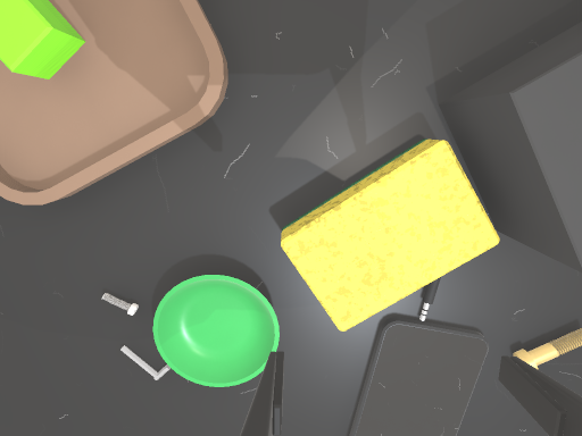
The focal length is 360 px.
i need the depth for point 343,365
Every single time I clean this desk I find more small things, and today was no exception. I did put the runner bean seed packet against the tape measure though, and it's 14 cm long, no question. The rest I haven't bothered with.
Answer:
In camera coordinates, point 343,365 has a depth of 25.7 cm.
